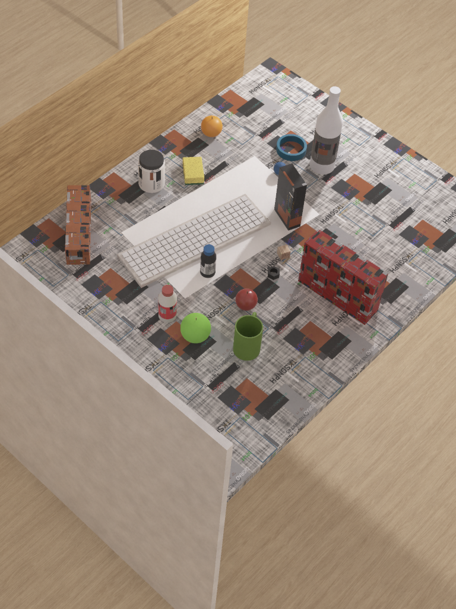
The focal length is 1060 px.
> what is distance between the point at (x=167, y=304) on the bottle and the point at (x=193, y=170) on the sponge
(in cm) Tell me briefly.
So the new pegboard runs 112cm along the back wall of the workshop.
Just about 53cm.
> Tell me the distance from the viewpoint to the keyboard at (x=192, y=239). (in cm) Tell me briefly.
Looks like 298cm.
